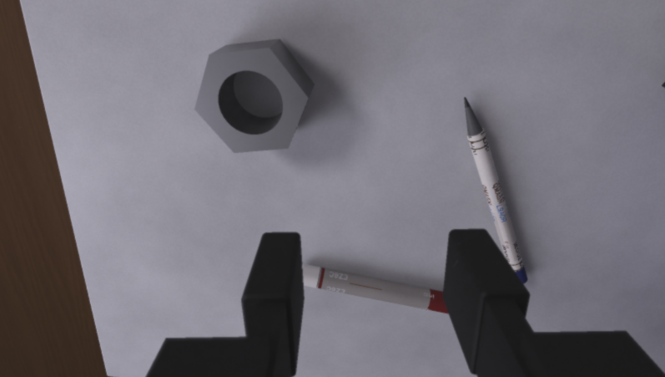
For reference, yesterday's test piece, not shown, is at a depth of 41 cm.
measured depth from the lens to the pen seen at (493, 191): 18.1 cm
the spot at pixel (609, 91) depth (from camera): 16.4 cm
